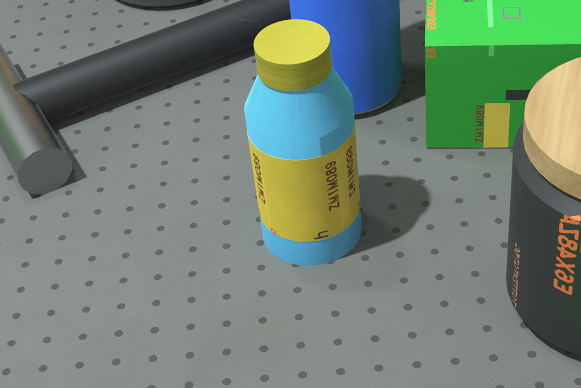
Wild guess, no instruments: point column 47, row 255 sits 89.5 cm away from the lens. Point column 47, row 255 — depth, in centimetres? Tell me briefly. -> Depth: 52.6 cm.
